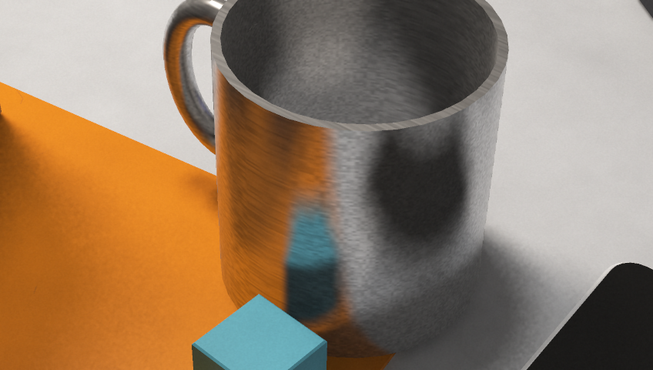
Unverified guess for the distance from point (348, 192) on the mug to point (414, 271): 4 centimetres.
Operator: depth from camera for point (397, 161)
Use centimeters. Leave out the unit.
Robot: 38.3
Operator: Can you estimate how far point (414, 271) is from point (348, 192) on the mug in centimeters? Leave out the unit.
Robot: 4.2
